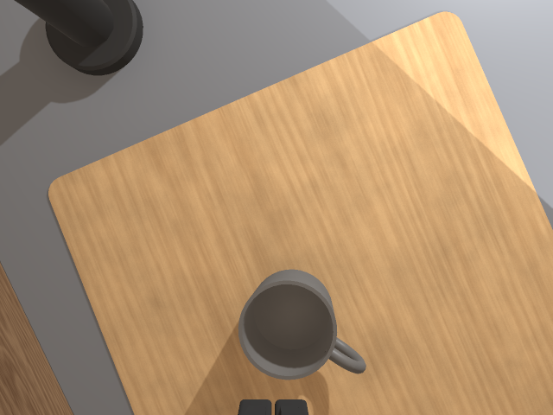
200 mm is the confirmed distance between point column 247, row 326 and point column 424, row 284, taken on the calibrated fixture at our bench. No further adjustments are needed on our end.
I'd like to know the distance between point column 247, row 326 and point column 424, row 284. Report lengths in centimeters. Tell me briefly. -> 20 cm, going by the figure you gave.
